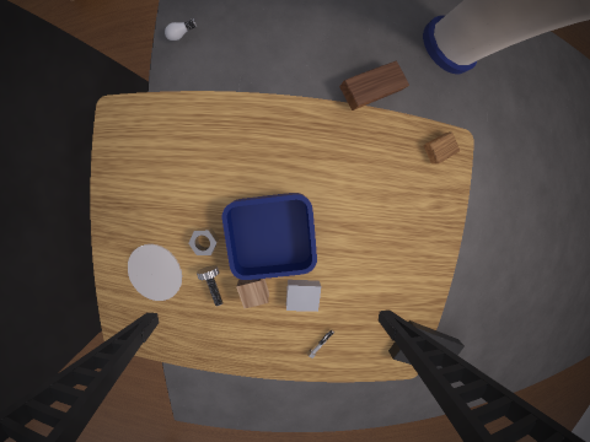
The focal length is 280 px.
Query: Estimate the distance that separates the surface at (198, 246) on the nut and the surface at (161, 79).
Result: 23 centimeters
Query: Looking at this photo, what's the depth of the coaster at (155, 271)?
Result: 35.2 centimeters
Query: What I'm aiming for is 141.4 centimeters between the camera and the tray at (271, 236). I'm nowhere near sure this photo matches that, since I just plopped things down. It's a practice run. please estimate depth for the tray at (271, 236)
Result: 35.3 centimeters
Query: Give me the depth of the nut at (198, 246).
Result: 34.4 centimeters
